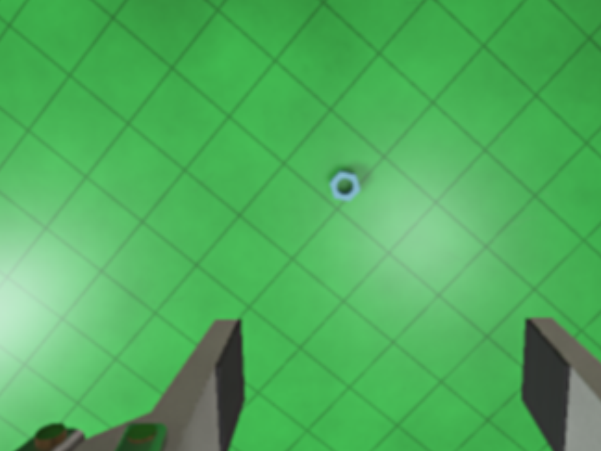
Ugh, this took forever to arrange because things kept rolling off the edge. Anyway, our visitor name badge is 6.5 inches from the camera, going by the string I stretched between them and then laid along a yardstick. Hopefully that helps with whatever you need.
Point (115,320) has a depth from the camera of 16.4 inches.
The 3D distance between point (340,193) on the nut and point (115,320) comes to 7.9 inches.
